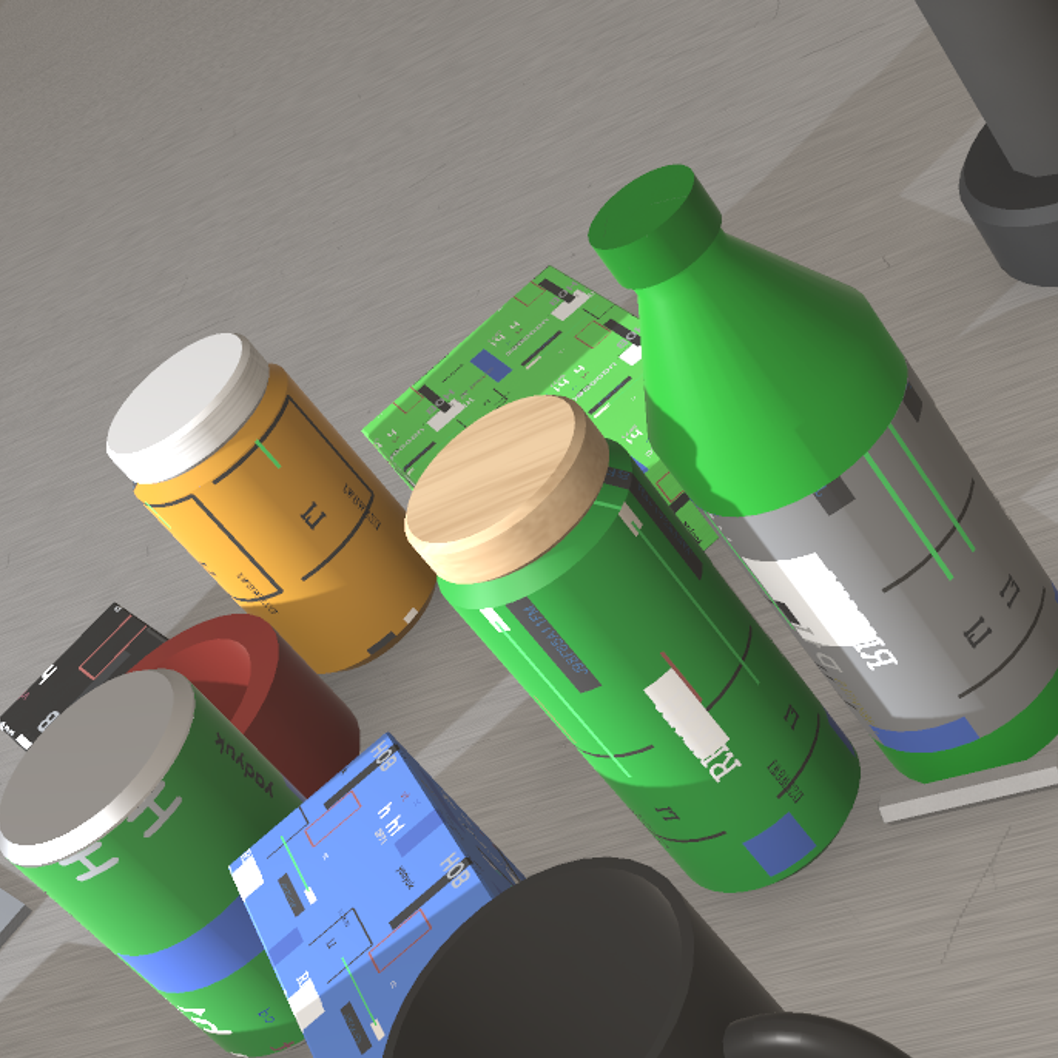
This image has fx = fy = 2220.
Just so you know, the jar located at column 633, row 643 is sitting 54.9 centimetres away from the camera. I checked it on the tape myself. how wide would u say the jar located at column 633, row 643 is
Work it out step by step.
Depth ~ 54.9 cm (your figure)
Edge pixels: (551, 718), (722, 575)
Span in the image = sqrt((722 - 551)**2 + (718 - 575)**2) = 223 px
Actual span = depth * span in the image / focal length = 54.9 * 223 / 2220 = 5.5 cm
